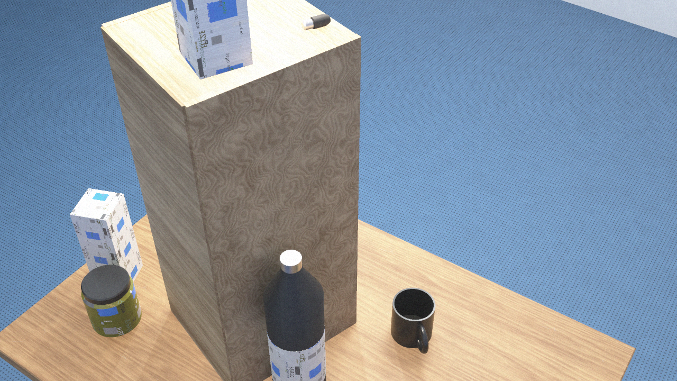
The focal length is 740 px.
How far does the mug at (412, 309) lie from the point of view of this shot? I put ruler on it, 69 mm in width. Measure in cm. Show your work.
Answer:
True size ≈ 6.9 cm, as given
Opposite edges: (391, 317), (432, 322)
Size in pixels = √((432 - 391)² + (322 - 317)²) = 41 px
Distance from the camera = focal length × true size / size in pixels = 740 × 6.9 / 41 = 124.5 cm
